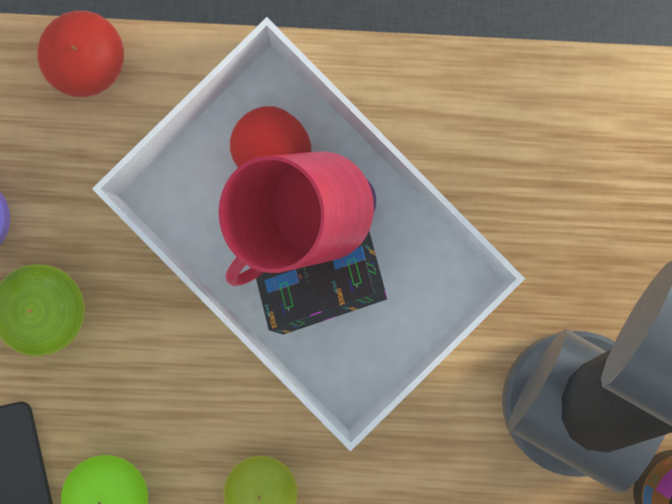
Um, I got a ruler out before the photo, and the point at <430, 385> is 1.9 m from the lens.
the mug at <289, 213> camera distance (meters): 1.8
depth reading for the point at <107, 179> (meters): 1.8
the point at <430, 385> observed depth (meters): 1.9
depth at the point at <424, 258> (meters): 1.9
